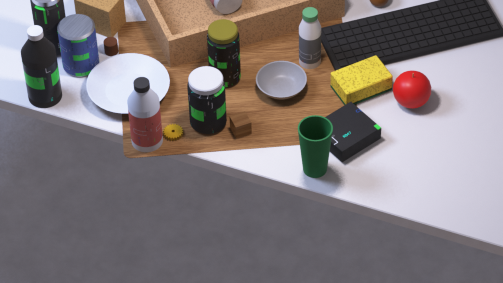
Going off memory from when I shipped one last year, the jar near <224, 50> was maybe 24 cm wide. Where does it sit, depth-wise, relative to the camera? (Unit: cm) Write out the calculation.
Physical size ≈ 6.2 cm
Opposite edges: (208, 53), (240, 52)
Size in the image = √((240 - 208)² + (53 - 52)²) = 32 px
Focal length ≈ 1750 px
Depth = focal length · physical size / size in the image = 1750 · 6.2 / 32 = 339.1 cm
